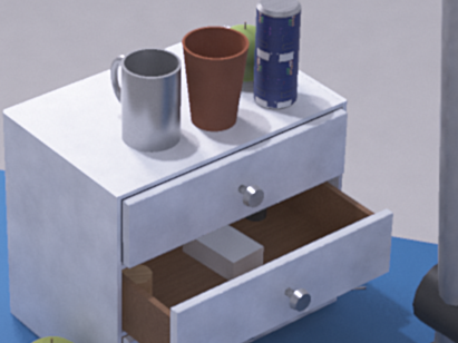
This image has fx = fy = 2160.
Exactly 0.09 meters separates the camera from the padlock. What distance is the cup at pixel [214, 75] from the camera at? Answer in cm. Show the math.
Real size ≈ 12.4 cm
Opposite edges: (215, 26), (215, 130)
Size in pixels = 130 - 26 = 104 px
Depth = focal length × real size / size in pixels = 2160 × 12.4 / 104 = 257.5 cm
